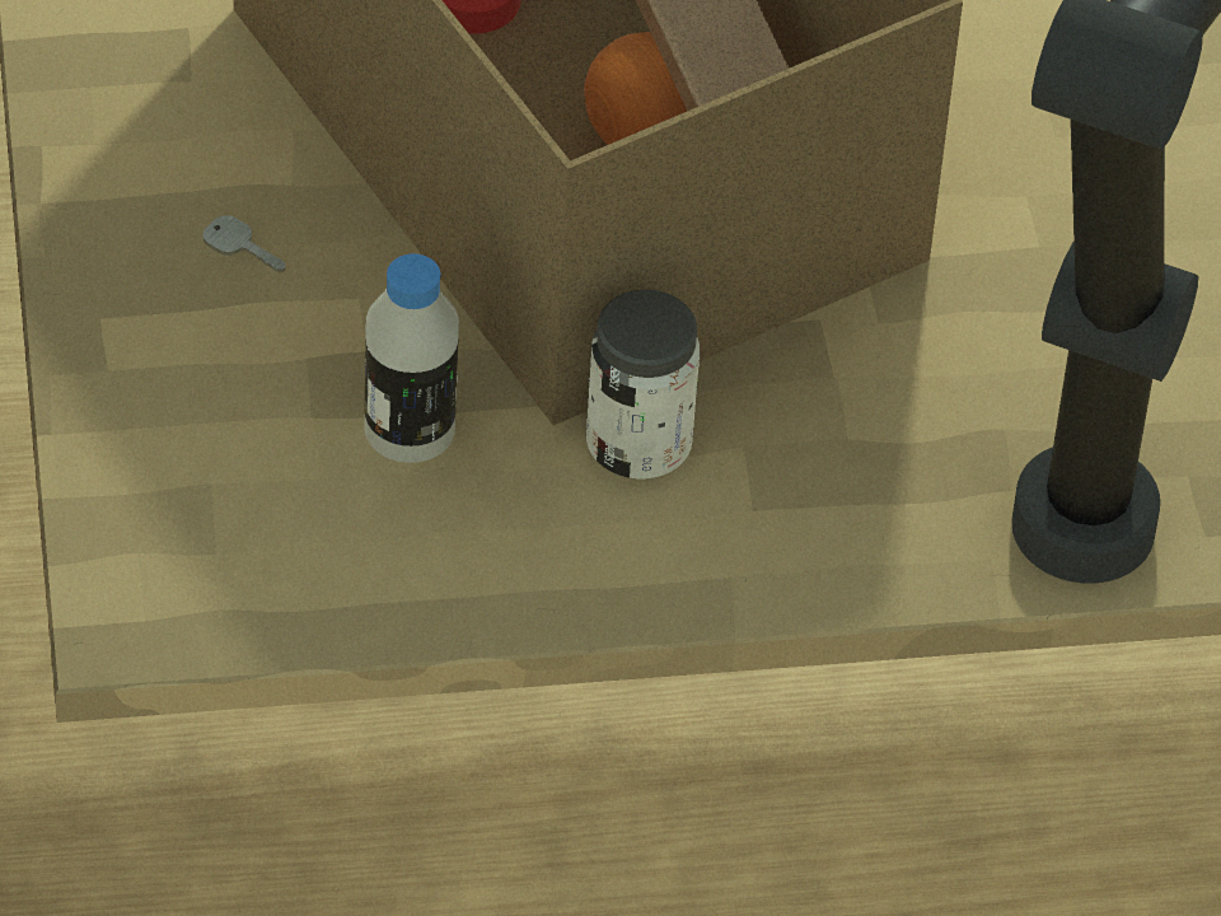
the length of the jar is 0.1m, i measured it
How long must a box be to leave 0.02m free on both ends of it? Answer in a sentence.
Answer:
That would be 0.14m.
